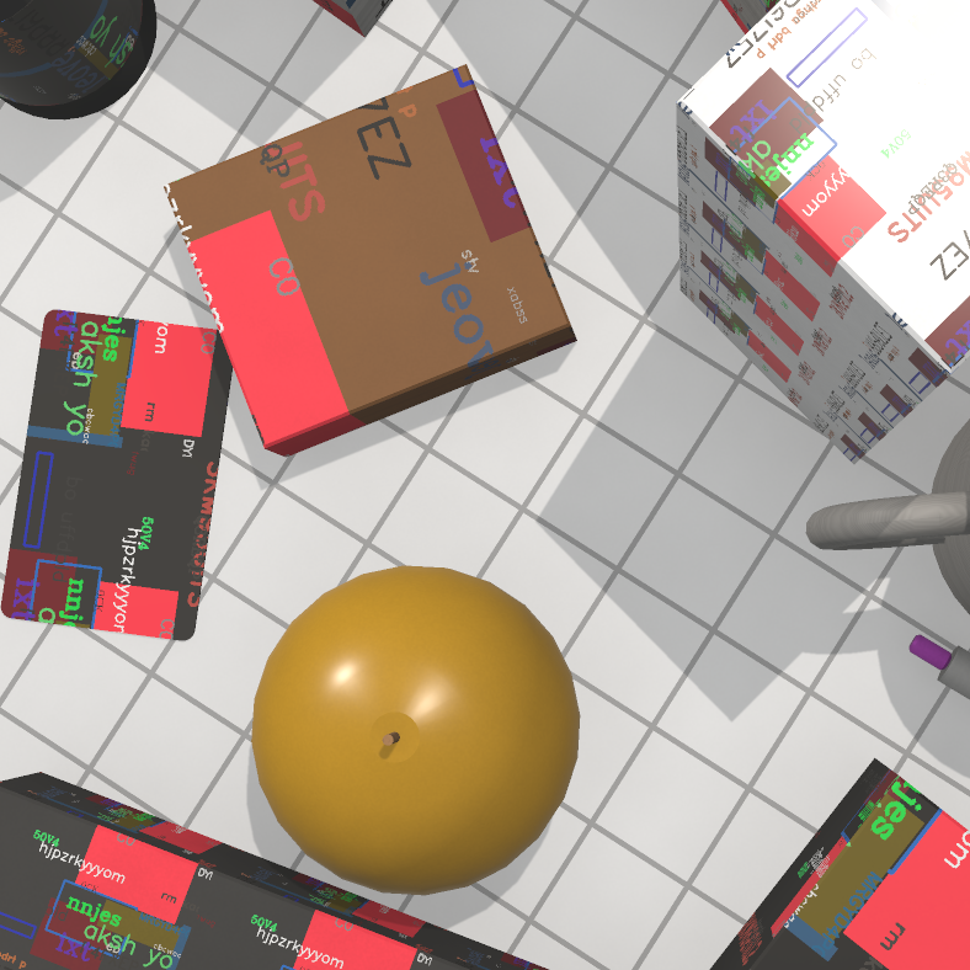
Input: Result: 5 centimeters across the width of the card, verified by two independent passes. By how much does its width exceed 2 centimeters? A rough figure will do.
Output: 3 centimeters
